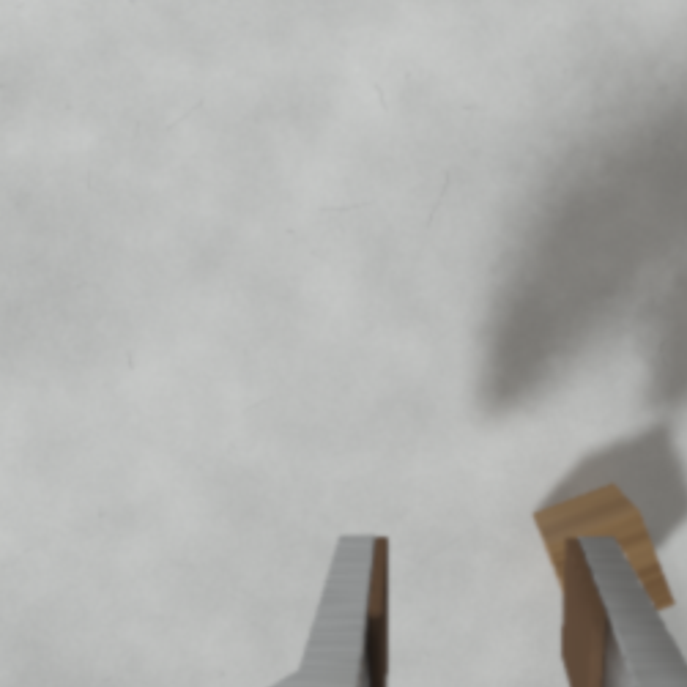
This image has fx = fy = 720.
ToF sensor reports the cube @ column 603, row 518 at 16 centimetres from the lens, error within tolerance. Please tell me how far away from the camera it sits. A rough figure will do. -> 16 centimetres
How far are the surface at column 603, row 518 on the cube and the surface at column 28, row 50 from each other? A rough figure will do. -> 18 centimetres
